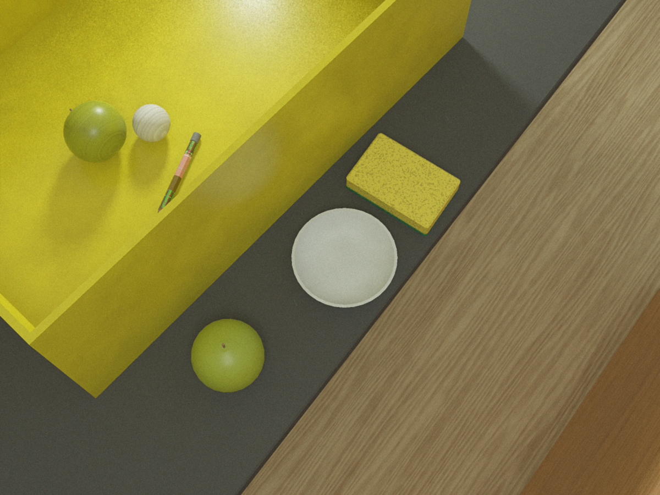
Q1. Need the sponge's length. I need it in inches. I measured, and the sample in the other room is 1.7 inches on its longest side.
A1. approx. 4.3 inches

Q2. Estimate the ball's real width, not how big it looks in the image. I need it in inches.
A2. approx. 1.7 inches

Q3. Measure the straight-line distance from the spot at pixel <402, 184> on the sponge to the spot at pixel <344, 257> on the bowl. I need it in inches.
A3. approx. 4.1 inches

